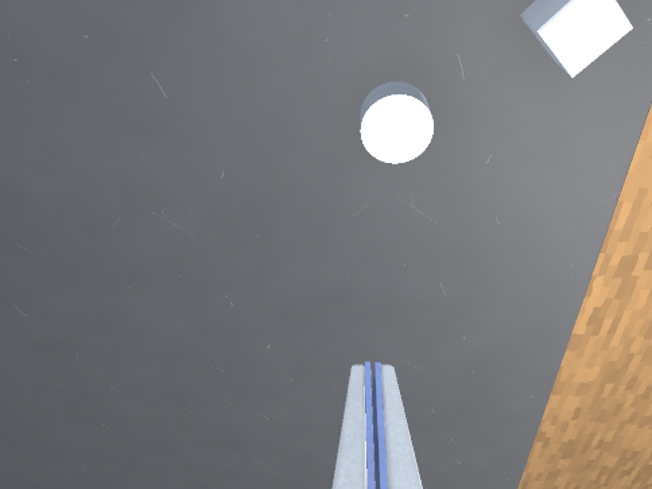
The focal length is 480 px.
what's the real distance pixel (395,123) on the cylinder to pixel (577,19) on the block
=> 12.5 centimeters.
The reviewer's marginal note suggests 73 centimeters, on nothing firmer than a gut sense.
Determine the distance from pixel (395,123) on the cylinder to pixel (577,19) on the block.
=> 12.5 centimeters.
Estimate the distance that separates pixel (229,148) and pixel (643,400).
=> 221.2 centimeters.
